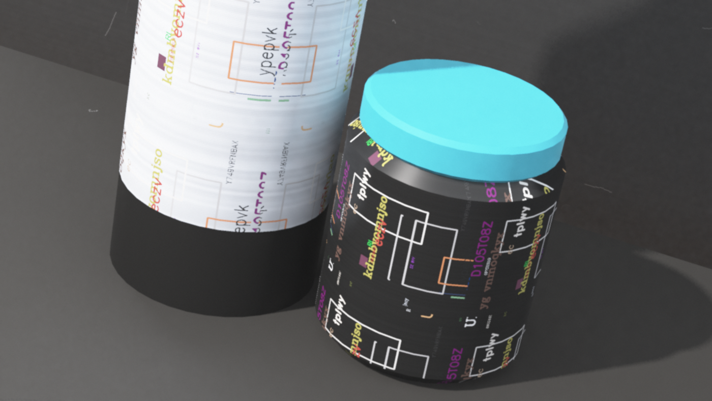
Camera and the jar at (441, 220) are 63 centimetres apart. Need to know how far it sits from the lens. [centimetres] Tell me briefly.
Depth: 63 centimeters.
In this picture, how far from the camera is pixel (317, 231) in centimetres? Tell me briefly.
Depth: 69.9 centimeters.
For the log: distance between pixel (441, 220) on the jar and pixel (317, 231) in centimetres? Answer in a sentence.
I get 8.4 centimeters.
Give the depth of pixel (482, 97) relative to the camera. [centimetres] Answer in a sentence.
That's 66 centimeters.
